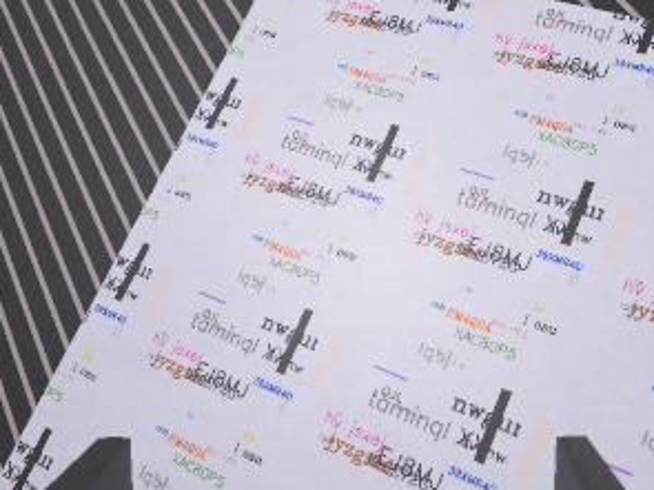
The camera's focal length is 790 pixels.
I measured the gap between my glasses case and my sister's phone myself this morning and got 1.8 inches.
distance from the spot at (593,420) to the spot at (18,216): 8.3 inches
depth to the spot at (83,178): 11.6 inches
